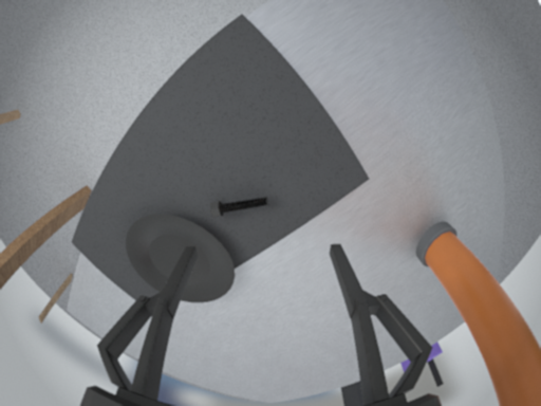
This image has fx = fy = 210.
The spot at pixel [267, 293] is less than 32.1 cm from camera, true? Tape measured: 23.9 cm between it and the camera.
Yes.
